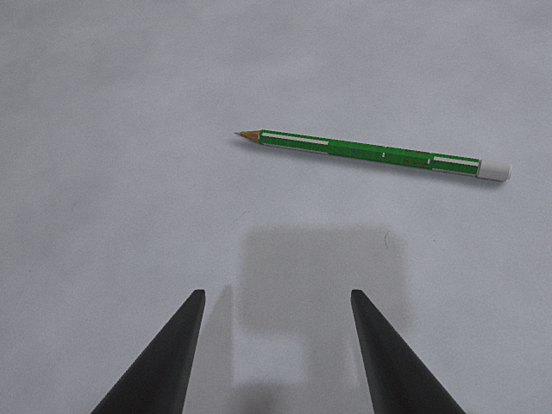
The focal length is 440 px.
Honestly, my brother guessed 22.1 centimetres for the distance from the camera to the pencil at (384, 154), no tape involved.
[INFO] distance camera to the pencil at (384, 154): 19.3 centimetres
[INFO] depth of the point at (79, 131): 25 centimetres
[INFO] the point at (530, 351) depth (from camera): 14.3 centimetres
